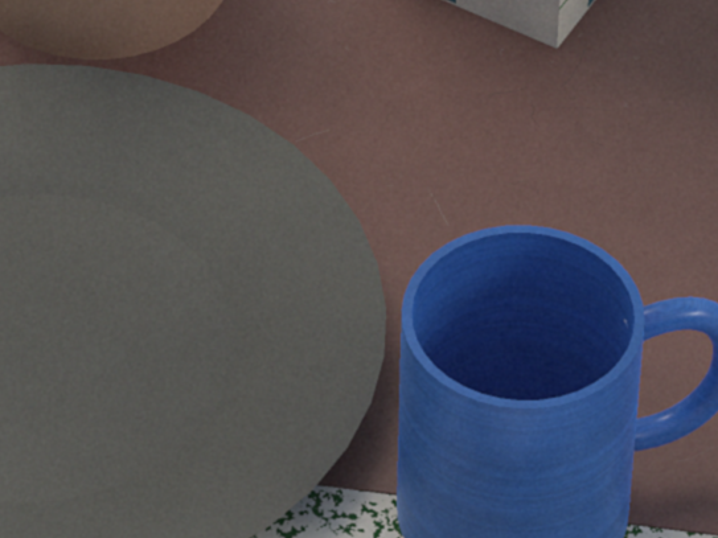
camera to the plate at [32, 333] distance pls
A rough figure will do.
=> 1.5 m.
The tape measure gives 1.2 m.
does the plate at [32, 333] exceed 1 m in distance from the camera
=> Yes.
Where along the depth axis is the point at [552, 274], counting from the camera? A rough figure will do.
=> 1.1 m.
